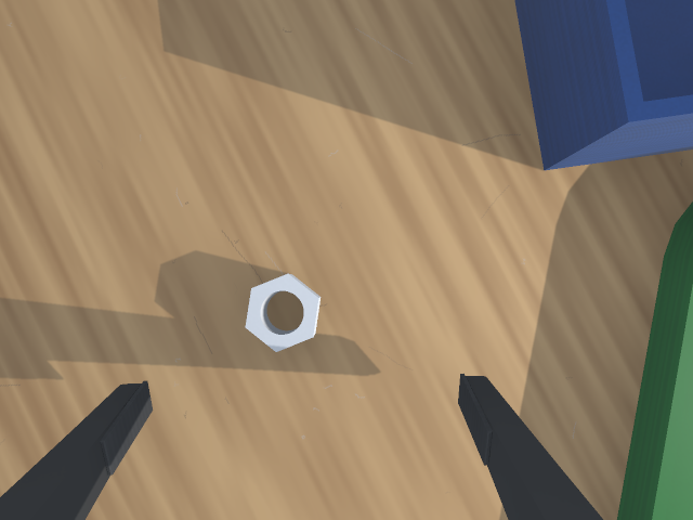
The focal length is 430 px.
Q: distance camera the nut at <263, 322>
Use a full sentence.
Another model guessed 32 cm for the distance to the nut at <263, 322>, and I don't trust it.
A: In camera coordinates, the nut at <263, 322> has a depth of 12.3 cm.
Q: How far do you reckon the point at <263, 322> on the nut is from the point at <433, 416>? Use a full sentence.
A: The segment joining the point at <263, 322> on the nut and the point at <433, 416> has a length of 5.8 cm.
